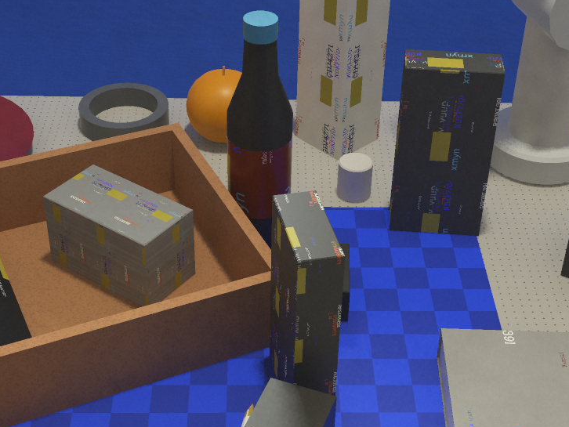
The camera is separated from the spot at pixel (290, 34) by 132 cm.
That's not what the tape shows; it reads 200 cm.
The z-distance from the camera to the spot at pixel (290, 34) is 200 cm.
